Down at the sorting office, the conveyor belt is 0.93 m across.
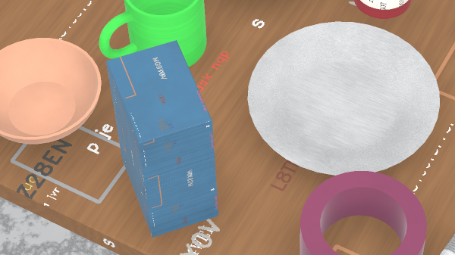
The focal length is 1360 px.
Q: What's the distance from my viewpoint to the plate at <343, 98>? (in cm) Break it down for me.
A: Actual size: about 18.4 cm
Opposite edges: (249, 106), (438, 89)
Size in the image = sqrt((438 - 249)^2 + (106 - 89)^2) = 190 px
Distance = focal length * actual size / size in the image = 1360 * 18.4 / 190 = 131.7 cm
